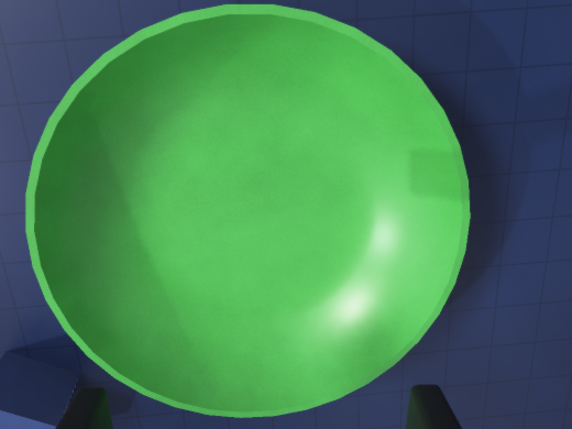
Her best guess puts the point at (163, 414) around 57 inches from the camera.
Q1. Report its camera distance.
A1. ~10.5 inches

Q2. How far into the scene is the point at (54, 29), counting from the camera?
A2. ~7.9 inches

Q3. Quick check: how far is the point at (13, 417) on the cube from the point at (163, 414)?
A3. ~2.9 inches

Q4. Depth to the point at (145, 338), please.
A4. ~8.9 inches

